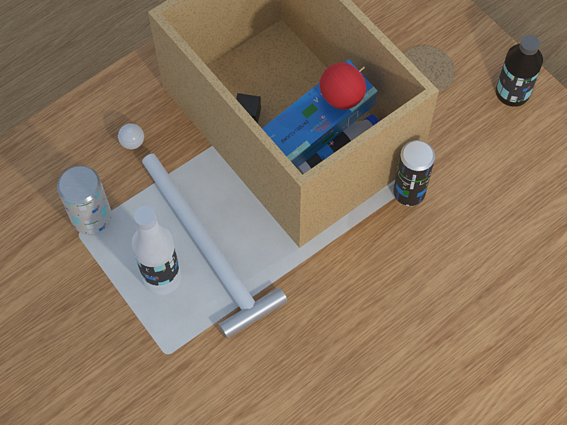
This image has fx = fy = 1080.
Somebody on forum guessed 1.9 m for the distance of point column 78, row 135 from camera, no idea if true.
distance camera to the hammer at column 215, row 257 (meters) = 1.7
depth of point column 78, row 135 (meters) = 1.82
